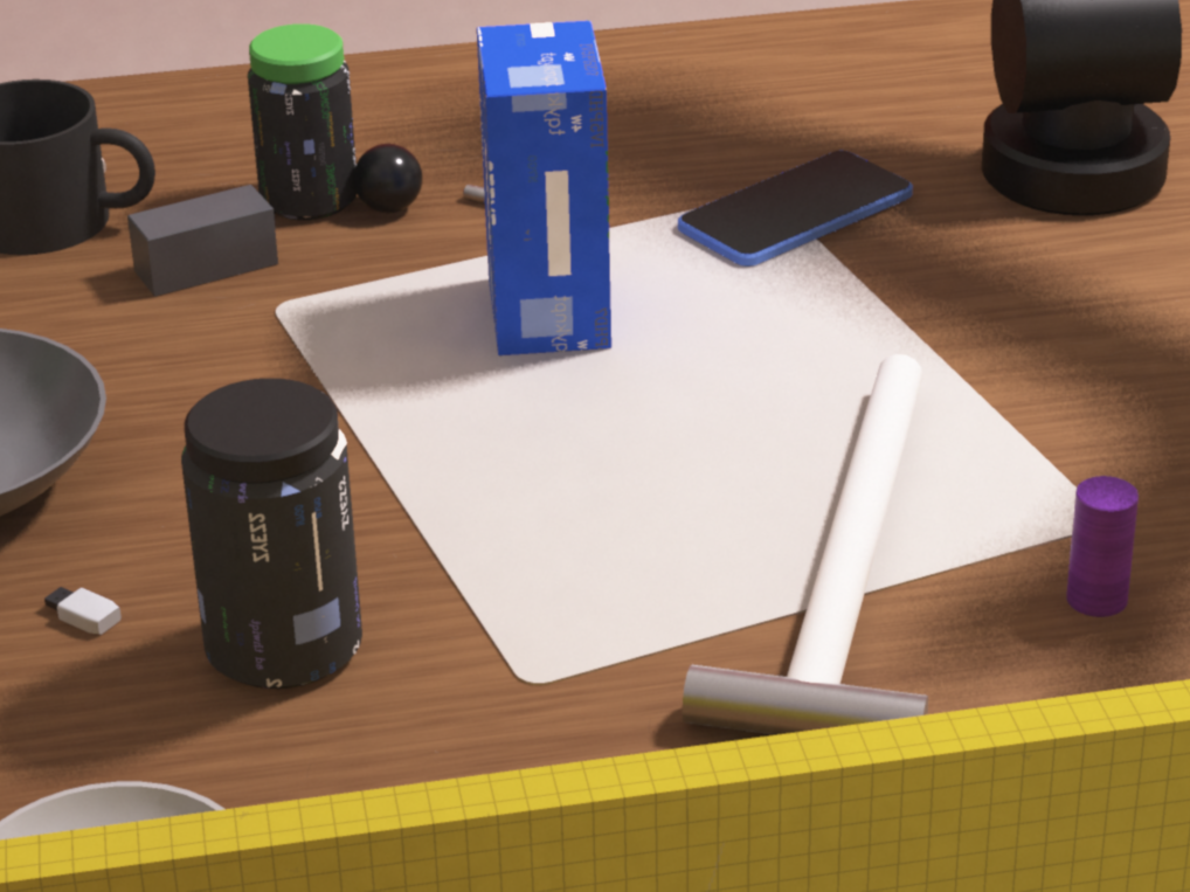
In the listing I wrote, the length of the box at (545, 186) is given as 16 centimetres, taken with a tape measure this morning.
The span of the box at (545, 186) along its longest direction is 16 centimetres.
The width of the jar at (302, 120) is 5 centimetres.
